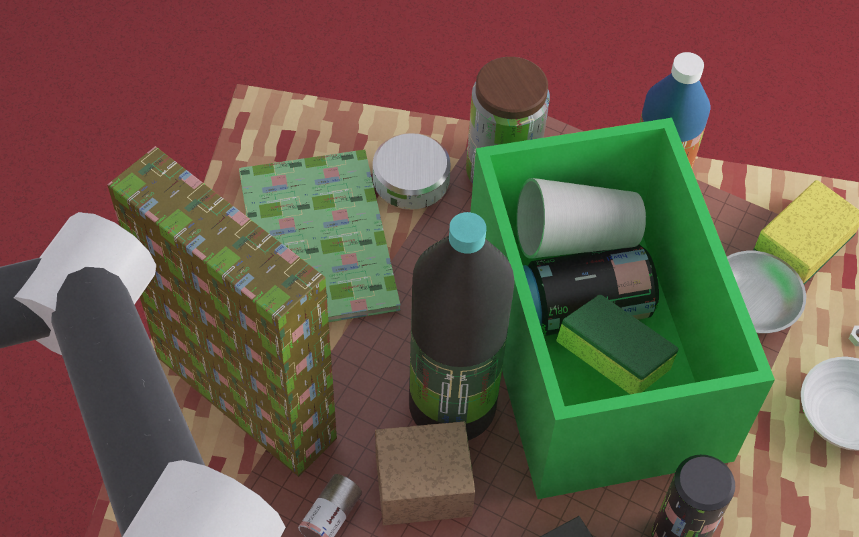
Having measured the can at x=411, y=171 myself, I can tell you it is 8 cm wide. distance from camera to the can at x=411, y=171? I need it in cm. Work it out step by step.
Real size = 8.0 cm, as given
Edge pixels: (372, 171), (449, 171)
Size in the image = 449 - 372 = 77 px
Focal length: about 1380 px
Distance from the camera = focal length * real size / size in the image = 1380 * 8.0 / 77 = 143.4 cm
